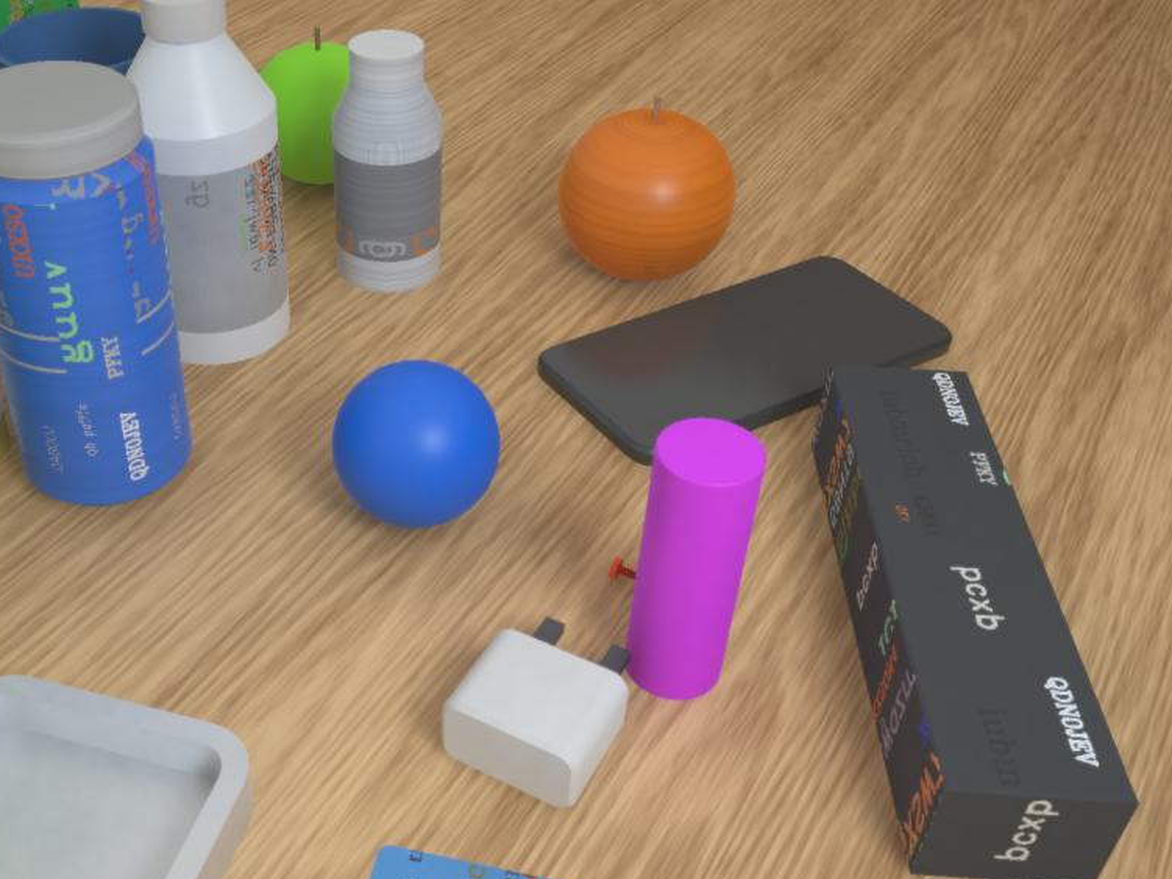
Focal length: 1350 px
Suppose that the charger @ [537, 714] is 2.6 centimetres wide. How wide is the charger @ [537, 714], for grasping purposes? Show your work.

Real span ≈ 2.6 cm (given)
Answer: 2.6 cm
